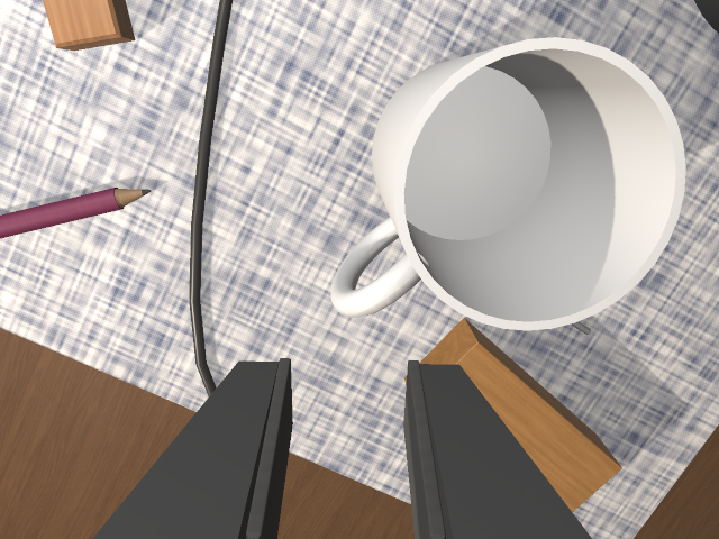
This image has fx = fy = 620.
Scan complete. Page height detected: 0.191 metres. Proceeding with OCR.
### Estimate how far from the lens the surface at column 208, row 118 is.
0.279 metres

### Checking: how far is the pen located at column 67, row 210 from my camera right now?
0.283 metres

